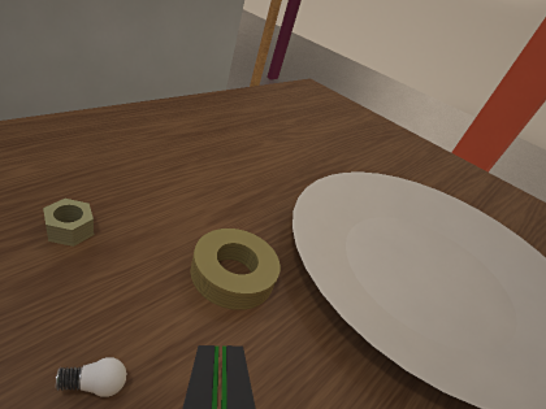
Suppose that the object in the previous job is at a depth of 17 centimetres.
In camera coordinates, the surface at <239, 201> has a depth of 35.7 centimetres.
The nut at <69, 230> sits 24.4 centimetres from the camera.
